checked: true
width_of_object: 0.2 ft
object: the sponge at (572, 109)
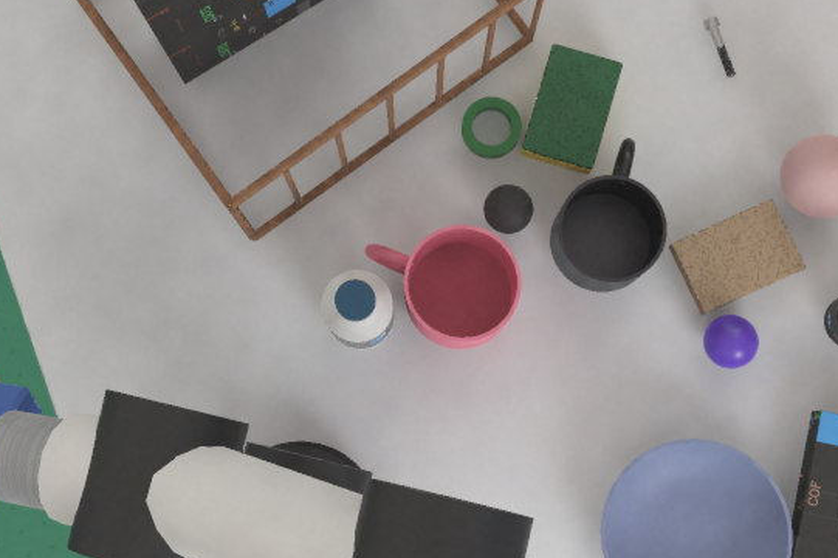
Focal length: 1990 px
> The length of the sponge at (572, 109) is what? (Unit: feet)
Roughly 0.3 ft
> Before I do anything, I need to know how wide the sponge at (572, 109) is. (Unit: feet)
0.2 ft
